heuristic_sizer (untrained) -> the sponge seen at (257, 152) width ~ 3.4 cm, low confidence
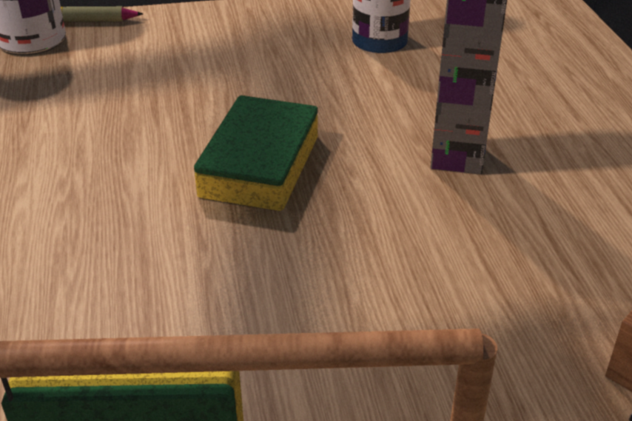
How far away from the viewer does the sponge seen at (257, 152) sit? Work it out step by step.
Real span ≈ 7.7 cm
Endpoints: (208, 143), (306, 159)
Span in the image = √((306 - 208)² + (159 - 143)²) = 99 px
Focal length ≈ 860 px
Distance from the camera = focal length · real span / span in the image = 860 · 7.7 / 99 = 66.9 cm
